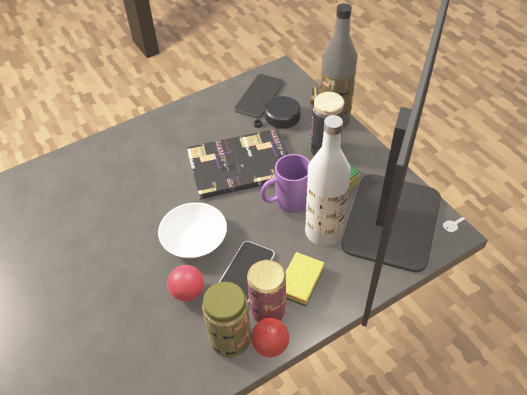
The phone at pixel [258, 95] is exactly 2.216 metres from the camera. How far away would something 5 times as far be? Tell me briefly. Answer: That comes to 11.08 metres.
